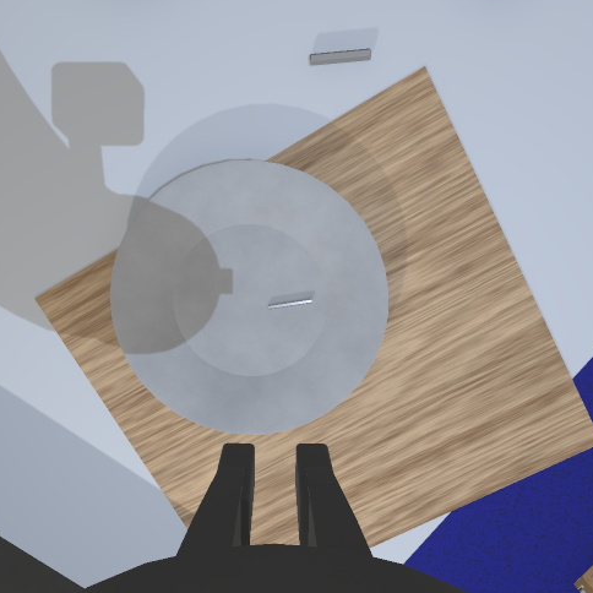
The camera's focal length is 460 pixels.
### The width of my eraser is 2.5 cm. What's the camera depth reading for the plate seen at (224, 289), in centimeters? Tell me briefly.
Around 38.6 cm.

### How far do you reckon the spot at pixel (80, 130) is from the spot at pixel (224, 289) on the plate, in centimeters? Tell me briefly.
Roughly 17.2 cm in a straight line.

